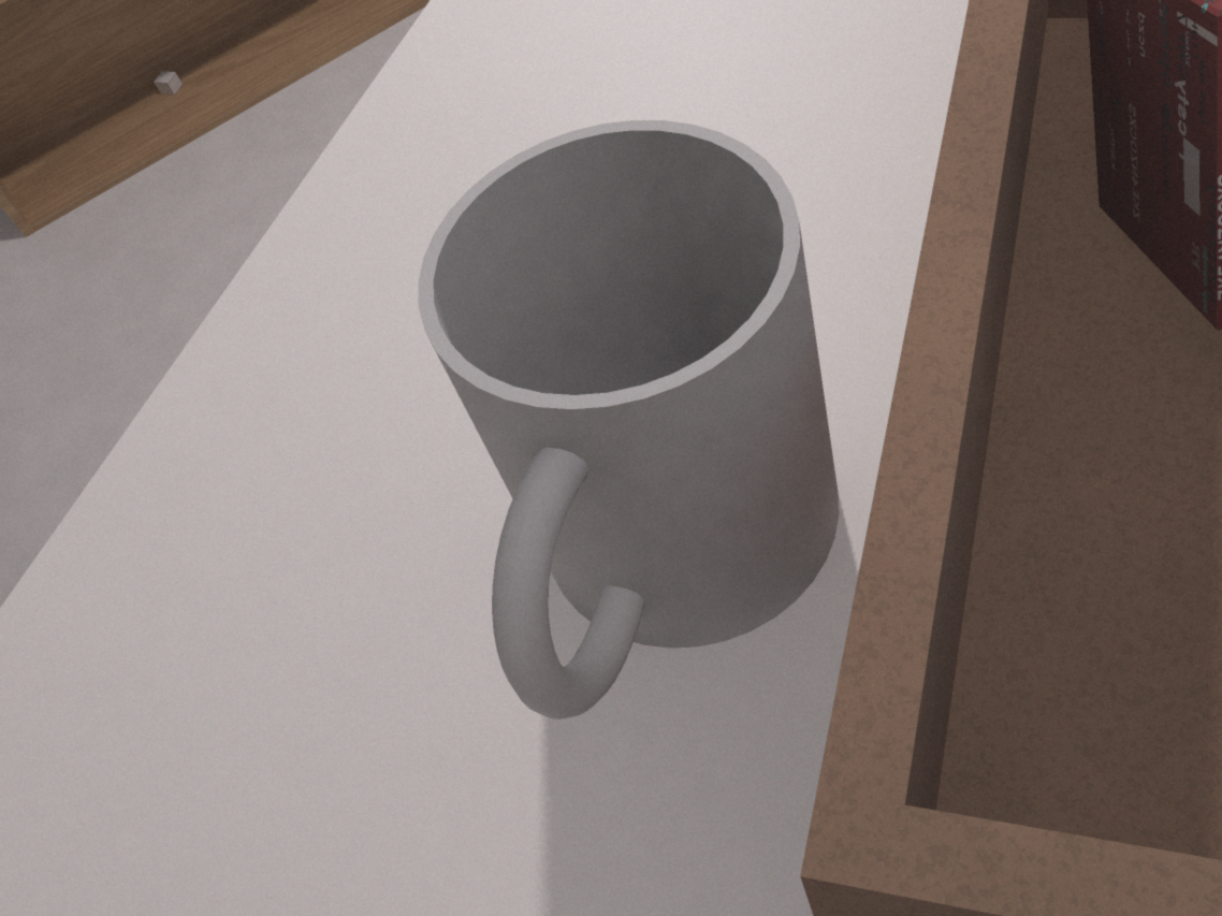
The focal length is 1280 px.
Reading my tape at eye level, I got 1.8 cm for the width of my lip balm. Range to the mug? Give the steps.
Physical size ≈ 6.7 cm
Endpoints: (484, 443), (820, 367)
Size in the image = √((820 − 484)² + (443 − 367)²) = 344 px
Depth = focal length × physical size / size in the image = 1280 × 6.7 / 344 = 24.9 cm
